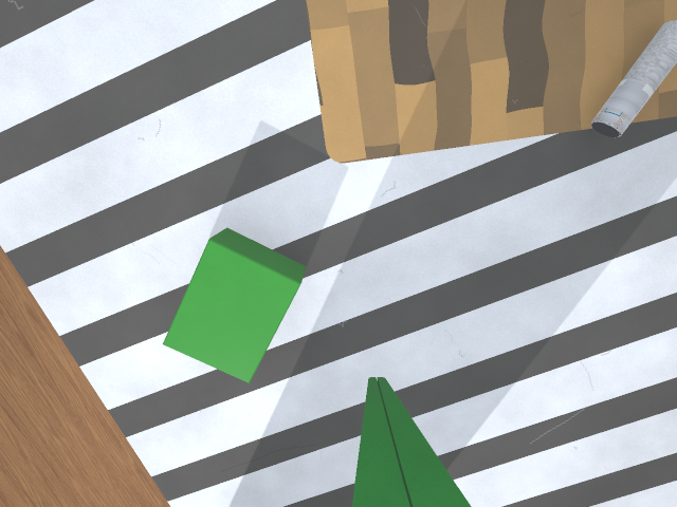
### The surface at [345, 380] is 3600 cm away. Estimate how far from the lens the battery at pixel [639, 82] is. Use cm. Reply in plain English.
That's 16.8 cm.

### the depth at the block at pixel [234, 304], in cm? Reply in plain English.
It's about 17.9 cm away.

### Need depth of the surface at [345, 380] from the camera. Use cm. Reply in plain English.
I think there's been a mix-up: it looks like 22.2 cm, not 3600 cm.

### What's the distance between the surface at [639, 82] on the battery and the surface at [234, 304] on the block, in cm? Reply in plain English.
Around 21.1 cm, point to point.

